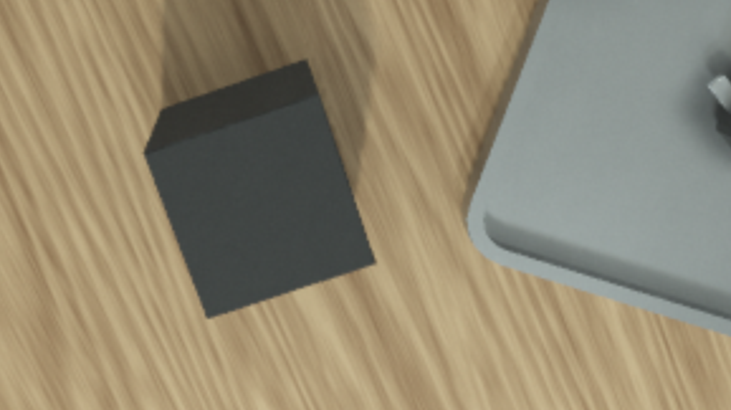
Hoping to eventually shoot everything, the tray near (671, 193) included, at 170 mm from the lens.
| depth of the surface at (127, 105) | 415 mm |
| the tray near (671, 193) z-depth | 446 mm |
